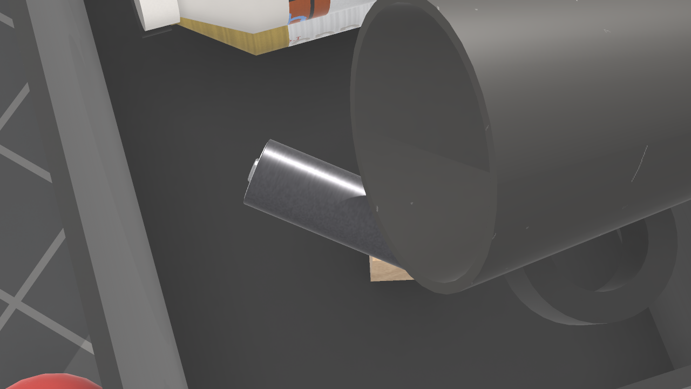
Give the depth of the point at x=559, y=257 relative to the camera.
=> About 49.8 cm.
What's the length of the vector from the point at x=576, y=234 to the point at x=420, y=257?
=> About 4.6 cm.
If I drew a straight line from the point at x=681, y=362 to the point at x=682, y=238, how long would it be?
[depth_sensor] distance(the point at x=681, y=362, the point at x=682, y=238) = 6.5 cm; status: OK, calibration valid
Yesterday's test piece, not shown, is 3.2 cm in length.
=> 6.5 cm.
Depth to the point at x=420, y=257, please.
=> About 32.3 cm.
